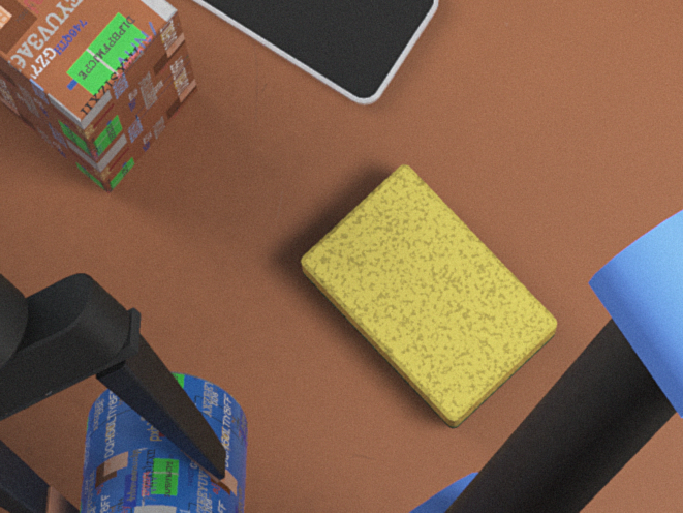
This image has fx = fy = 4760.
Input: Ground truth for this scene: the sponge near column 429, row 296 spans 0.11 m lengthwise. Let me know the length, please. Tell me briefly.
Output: 0.11 m, going by the figure you gave.
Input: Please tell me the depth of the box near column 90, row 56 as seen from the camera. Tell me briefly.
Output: It's 2.14 m away.
